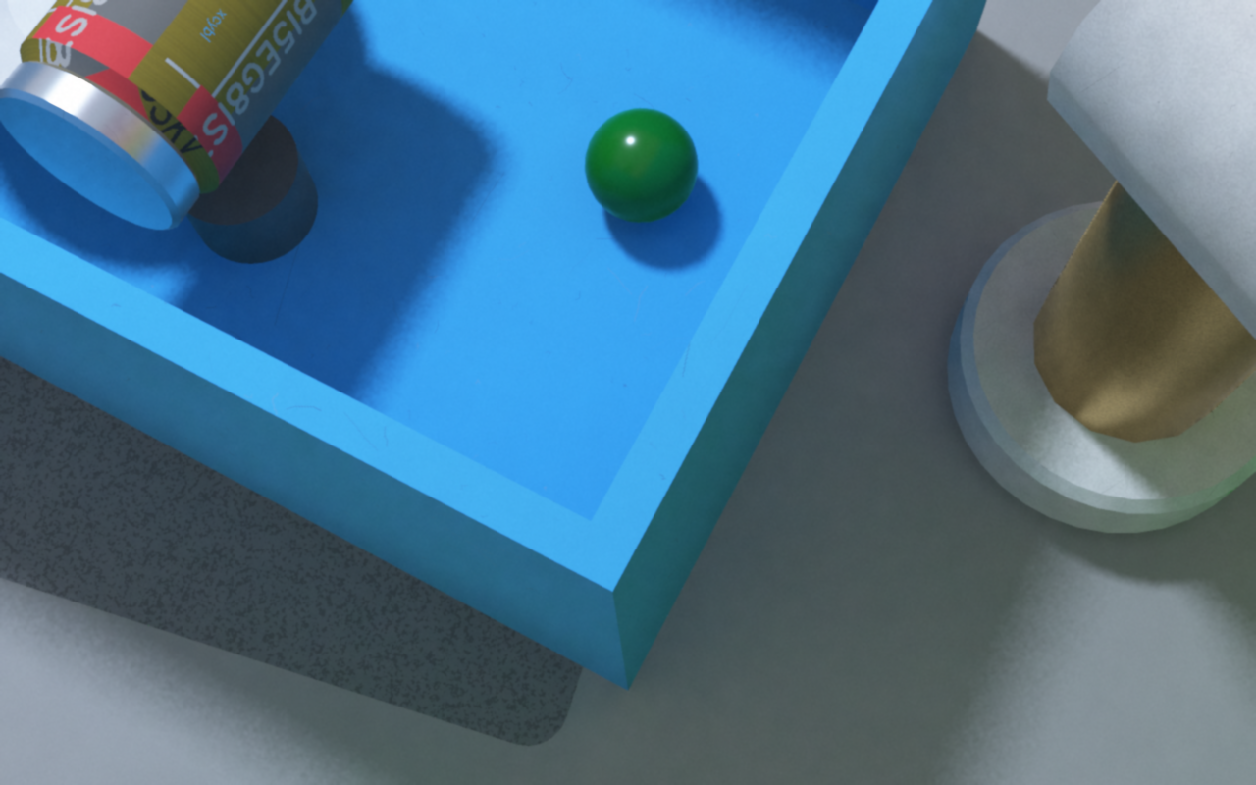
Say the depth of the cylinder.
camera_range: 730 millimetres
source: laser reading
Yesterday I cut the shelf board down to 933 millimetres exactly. 730 millimetres
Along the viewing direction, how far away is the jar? ~615 millimetres
